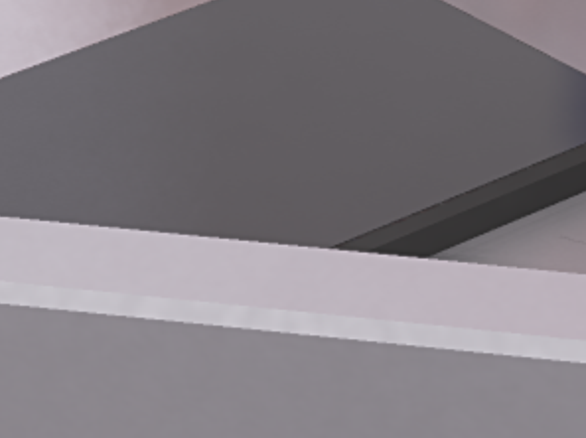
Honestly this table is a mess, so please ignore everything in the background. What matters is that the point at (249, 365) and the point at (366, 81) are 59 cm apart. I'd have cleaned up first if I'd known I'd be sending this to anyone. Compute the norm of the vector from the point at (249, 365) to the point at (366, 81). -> 59 cm
